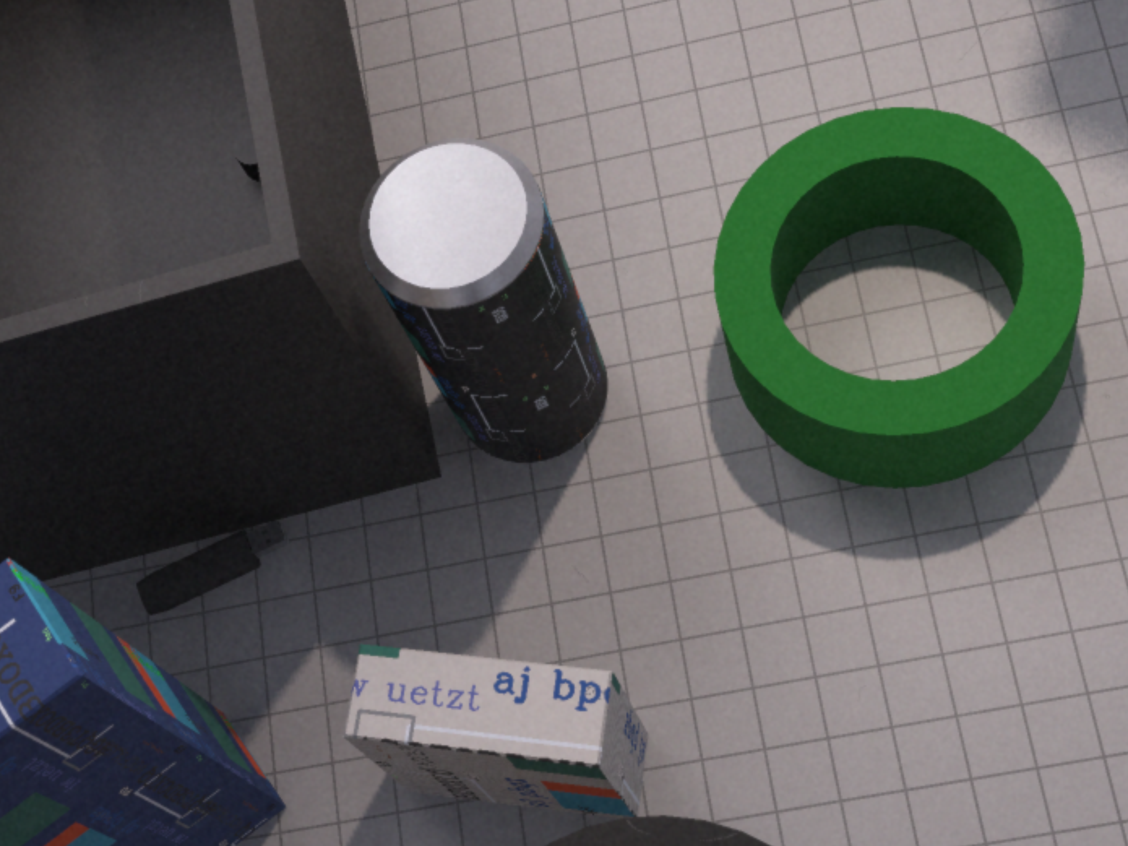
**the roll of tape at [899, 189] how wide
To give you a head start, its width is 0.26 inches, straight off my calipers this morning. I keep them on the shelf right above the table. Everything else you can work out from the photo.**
0.26 inches can't be right. It looks like about 4.3 inches.

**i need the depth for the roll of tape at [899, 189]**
25.5 inches

